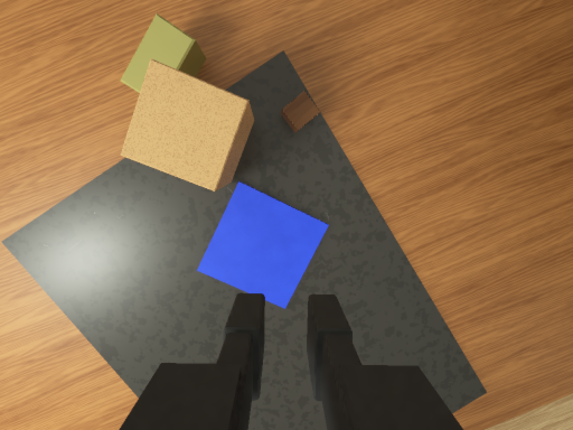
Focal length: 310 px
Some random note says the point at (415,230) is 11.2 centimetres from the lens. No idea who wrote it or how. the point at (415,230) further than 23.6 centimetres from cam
Yep.

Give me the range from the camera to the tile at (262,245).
~30 centimetres.

